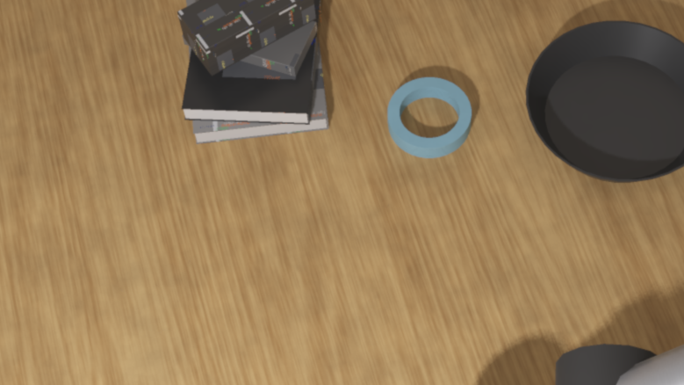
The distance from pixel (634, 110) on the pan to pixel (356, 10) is 0.39 m.
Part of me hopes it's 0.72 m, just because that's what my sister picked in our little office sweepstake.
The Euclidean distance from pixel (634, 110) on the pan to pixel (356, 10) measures 0.39 m.
